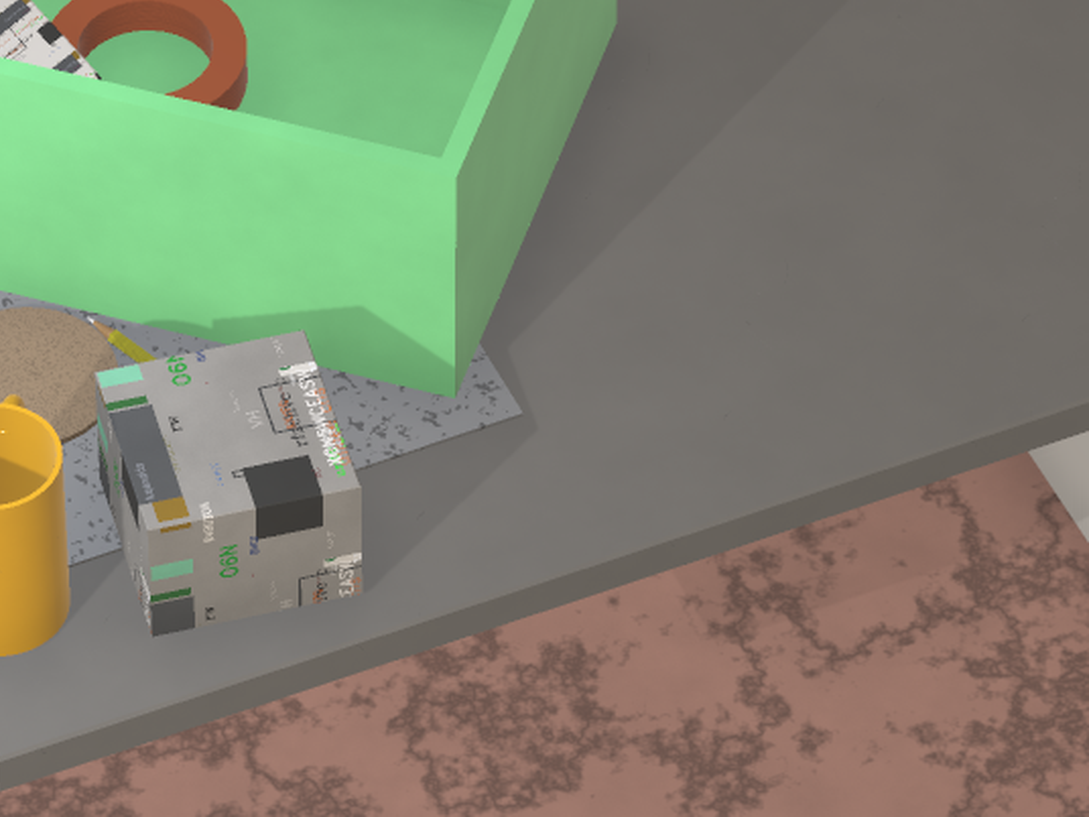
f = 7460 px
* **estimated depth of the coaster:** 403 cm
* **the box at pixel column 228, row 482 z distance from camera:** 386 cm
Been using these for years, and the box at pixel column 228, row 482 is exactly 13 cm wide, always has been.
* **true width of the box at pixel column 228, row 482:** 13 cm
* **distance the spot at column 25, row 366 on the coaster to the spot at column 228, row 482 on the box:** 20 cm
